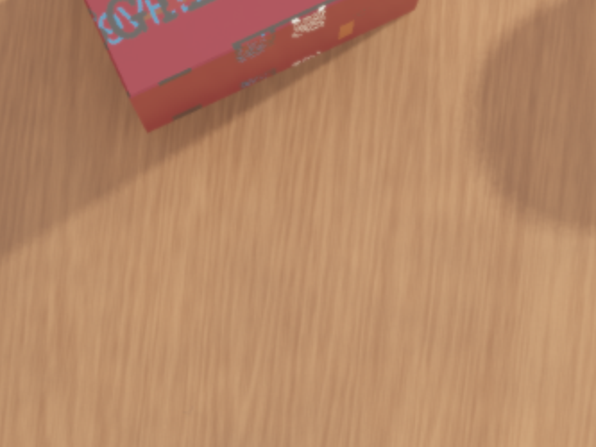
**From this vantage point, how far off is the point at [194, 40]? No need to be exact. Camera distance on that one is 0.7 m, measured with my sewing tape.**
0.7 m

